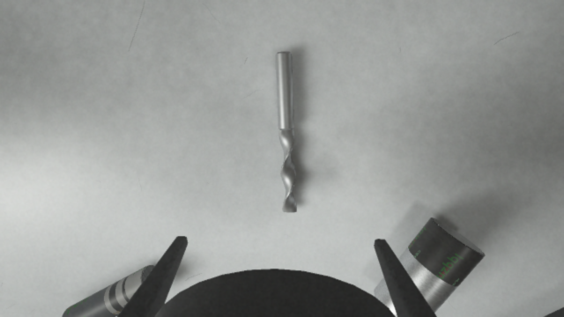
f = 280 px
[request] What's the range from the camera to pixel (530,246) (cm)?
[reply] 18.5
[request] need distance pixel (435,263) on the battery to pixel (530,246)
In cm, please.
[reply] 8.2
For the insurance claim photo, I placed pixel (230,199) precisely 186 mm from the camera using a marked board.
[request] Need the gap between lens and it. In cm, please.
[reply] 18.6
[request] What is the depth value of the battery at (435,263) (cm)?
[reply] 15.8
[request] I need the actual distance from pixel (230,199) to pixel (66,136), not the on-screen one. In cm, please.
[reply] 11.1
